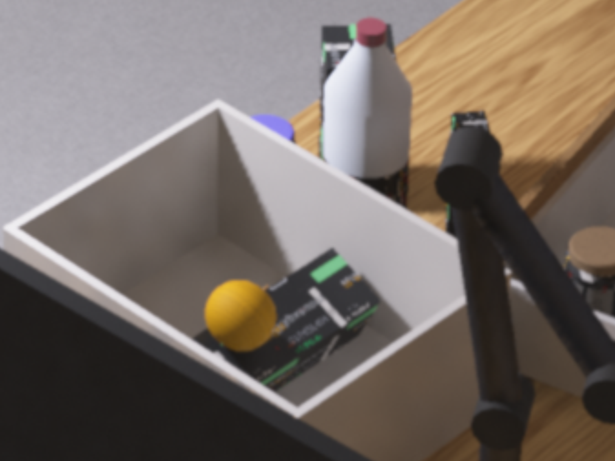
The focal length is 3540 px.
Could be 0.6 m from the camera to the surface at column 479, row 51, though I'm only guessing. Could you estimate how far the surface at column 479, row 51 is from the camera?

4 m.

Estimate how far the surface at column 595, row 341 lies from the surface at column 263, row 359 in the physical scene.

0.5 m.

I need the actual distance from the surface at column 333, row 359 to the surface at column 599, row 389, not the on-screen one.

0.5 m.

